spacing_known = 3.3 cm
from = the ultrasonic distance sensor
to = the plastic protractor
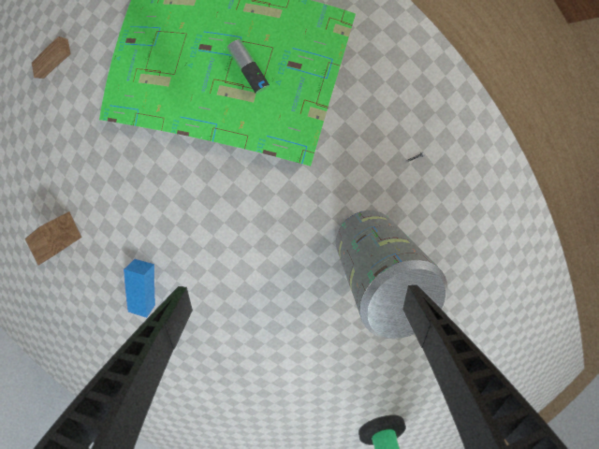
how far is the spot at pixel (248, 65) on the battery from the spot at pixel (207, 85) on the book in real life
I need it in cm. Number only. 4.4
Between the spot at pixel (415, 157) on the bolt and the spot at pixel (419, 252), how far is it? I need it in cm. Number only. 11.8
